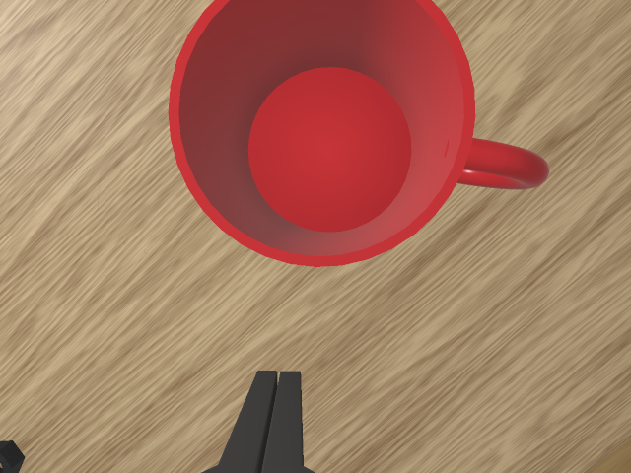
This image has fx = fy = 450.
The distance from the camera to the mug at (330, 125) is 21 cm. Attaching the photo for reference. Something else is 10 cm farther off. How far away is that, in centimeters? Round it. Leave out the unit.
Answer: 31
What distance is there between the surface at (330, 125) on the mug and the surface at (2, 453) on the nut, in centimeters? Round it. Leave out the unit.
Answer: 23
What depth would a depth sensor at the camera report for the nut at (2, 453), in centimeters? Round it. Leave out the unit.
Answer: 23
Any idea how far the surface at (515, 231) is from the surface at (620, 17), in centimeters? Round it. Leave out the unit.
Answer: 11
